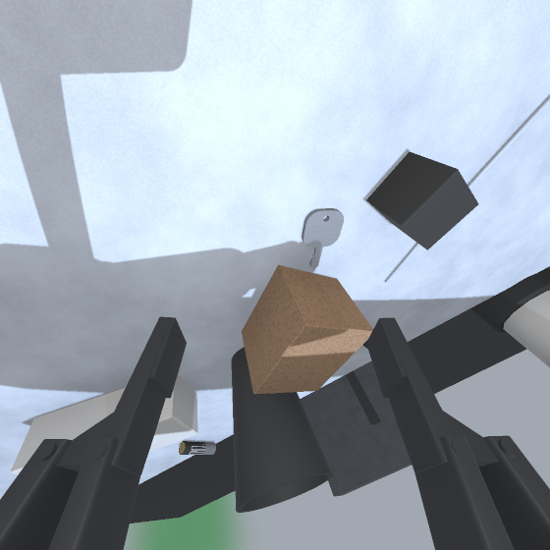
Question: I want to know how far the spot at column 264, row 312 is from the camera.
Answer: 16.9 centimeters.

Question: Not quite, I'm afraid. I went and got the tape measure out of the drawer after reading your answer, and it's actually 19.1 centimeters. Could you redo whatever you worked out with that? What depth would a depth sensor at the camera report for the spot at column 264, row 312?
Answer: 19.1 centimeters.

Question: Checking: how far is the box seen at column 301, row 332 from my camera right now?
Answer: 14.6 centimeters.

